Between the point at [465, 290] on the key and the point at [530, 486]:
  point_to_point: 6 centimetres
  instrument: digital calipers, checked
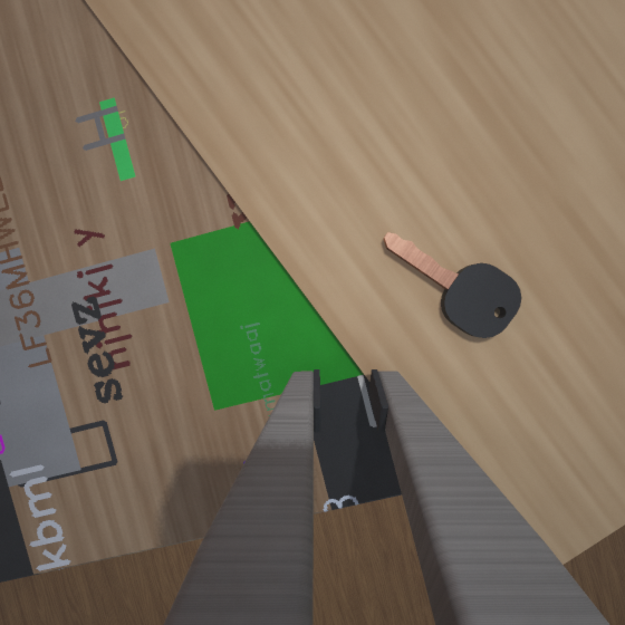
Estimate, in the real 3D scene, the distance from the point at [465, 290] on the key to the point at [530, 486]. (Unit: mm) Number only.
60
